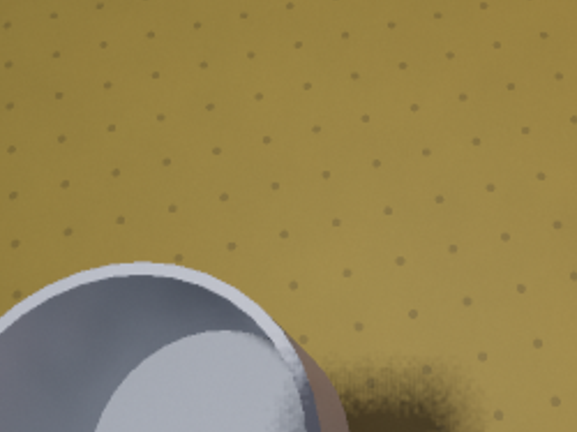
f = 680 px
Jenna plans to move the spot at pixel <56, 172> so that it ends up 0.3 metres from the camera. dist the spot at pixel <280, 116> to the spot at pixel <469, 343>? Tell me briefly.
Roughly 0.113 metres.
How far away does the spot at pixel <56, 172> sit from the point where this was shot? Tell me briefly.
0.278 metres from the camera.
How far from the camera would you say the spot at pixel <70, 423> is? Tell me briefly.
Approximately 0.221 metres.
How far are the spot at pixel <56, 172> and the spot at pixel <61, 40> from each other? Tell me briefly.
Somewhere around 0.06 metres.
